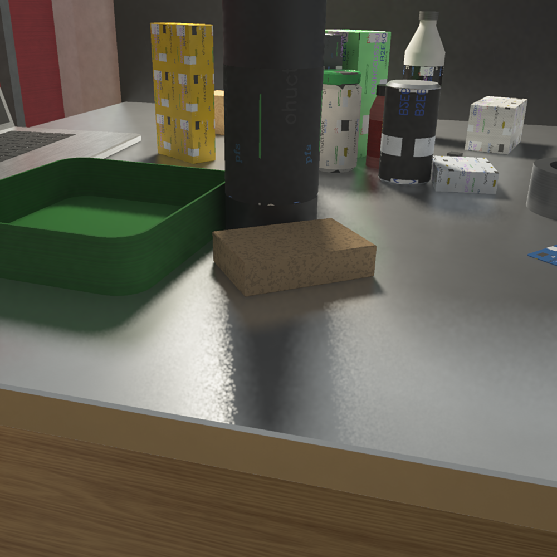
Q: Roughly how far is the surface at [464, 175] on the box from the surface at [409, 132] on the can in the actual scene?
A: The surface at [464, 175] on the box and the surface at [409, 132] on the can are 84 millimeters apart.
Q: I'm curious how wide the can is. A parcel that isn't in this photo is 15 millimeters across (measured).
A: The true width of the can is 64 millimeters.
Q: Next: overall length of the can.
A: The span of the can along its longest direction is 125 millimeters.
